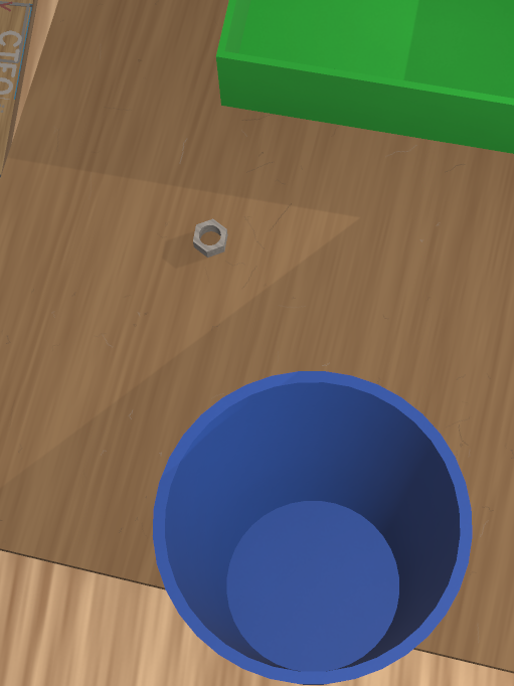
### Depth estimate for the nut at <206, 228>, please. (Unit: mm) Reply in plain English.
Relative to the camera, the nut at <206, 228> sits at a depth of 558 millimeters.

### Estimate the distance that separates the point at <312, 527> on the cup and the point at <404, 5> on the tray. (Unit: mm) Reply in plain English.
Between the point at <312, 527> on the cup and the point at <404, 5> on the tray, the distance is 174 millimeters.

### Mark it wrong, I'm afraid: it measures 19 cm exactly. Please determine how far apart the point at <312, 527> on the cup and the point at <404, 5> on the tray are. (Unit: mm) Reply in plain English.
Taking depth into account, the point at <312, 527> on the cup and the point at <404, 5> on the tray are 190 millimeters apart.

